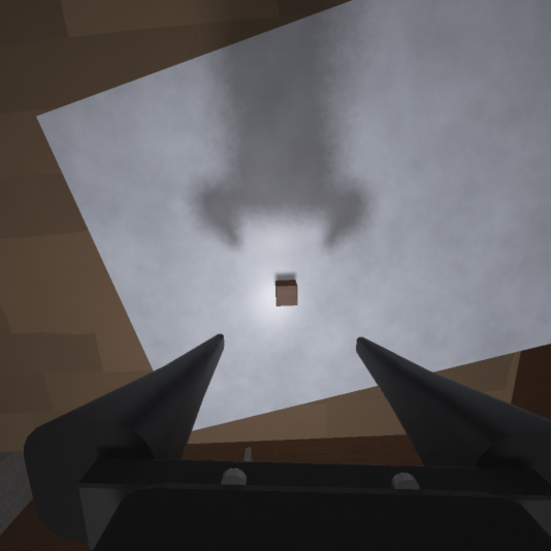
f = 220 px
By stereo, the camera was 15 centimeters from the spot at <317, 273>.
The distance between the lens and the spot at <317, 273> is 15 centimeters.
